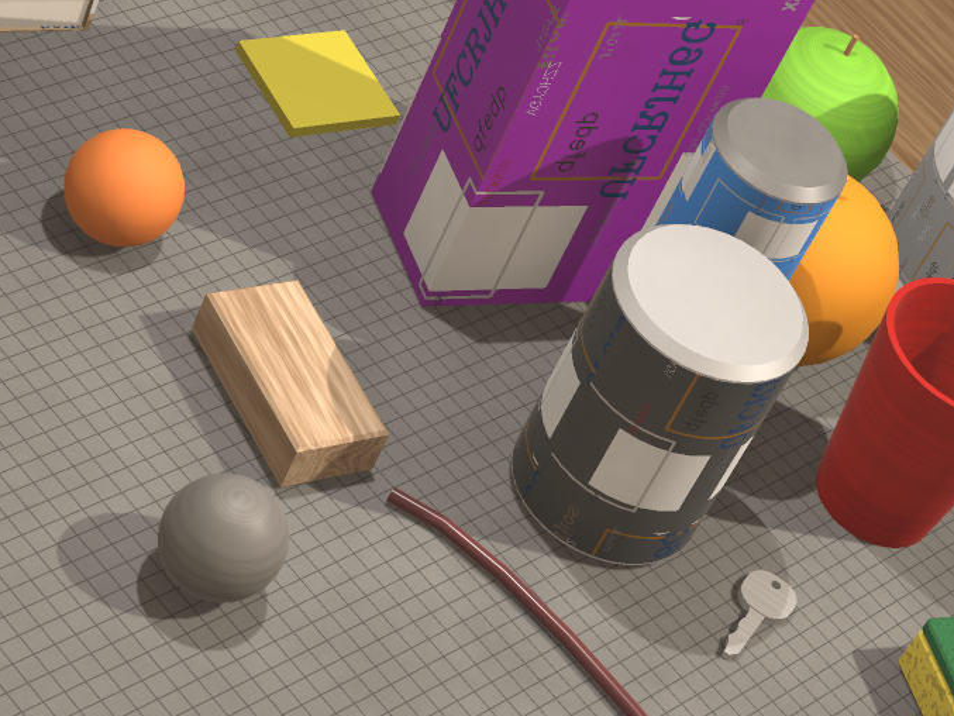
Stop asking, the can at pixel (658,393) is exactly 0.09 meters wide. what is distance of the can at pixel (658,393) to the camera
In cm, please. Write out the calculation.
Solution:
Real span = 9.0 cm (your figure)
Edge pixels: (569, 342), (746, 448)
Apparent span = sqrt((746 - 569)^2 + (448 - 342)^2) = 206 px
Focal length ≈ 2920 px
Depth = focal length * real span / apparent span = 2920 * 9.0 / 206 = 127.6 cm
